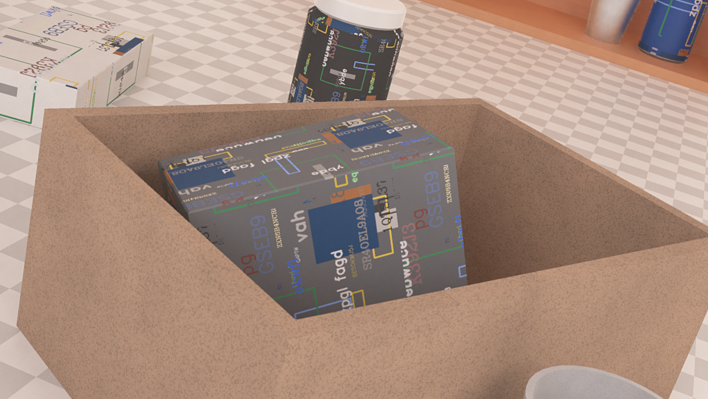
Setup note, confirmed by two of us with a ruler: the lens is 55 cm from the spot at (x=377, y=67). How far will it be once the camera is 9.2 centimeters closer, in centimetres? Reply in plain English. That would be 45.8 centimeters.
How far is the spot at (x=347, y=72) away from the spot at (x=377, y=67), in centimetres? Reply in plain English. Straight line: 1.7 centimeters.
